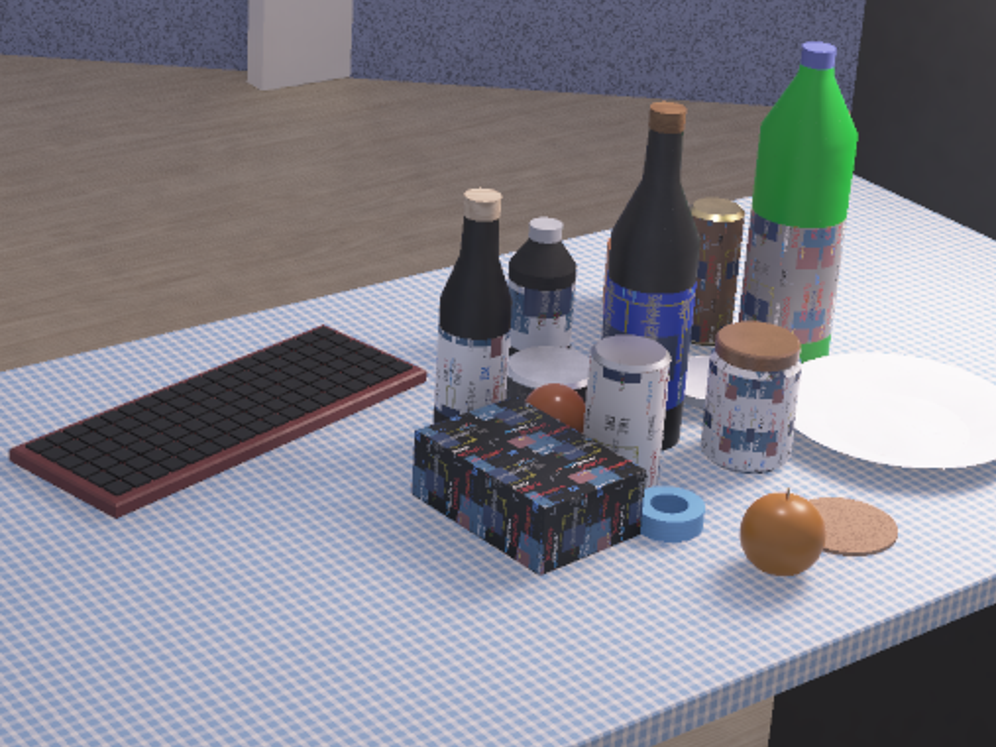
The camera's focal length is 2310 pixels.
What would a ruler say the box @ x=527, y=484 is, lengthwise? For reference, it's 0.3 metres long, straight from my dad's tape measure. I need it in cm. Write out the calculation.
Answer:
True size ≈ 30.0 cm, as given
So the length is 30.0 cm.
